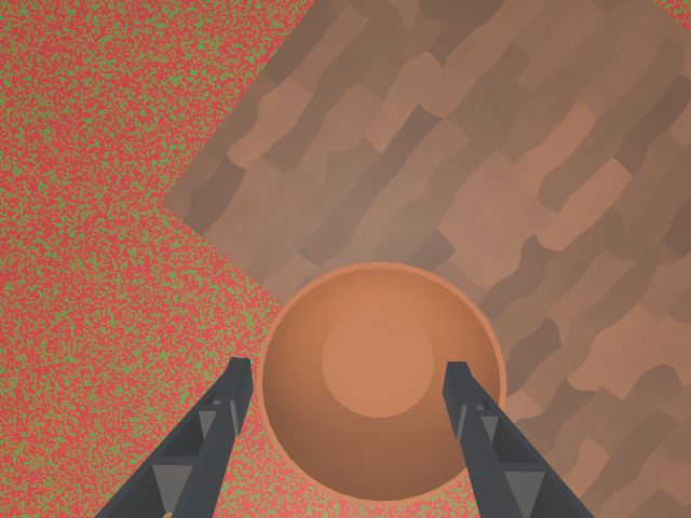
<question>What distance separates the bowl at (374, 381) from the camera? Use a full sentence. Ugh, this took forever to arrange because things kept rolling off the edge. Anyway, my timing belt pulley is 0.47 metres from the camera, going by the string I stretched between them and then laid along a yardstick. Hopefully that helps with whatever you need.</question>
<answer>The range from the camera to the bowl at (374, 381) is 0.235 metres.</answer>
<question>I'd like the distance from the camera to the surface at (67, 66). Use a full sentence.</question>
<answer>Relative to the camera, the surface at (67, 66) sits at a depth of 0.24 metres.</answer>
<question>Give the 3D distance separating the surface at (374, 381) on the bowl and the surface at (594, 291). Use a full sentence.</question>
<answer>The 3D distance between the surface at (374, 381) on the bowl and the surface at (594, 291) comes to 0.139 metres.</answer>
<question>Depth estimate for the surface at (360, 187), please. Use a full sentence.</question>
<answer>In camera coordinates, the surface at (360, 187) has a depth of 0.233 metres.</answer>
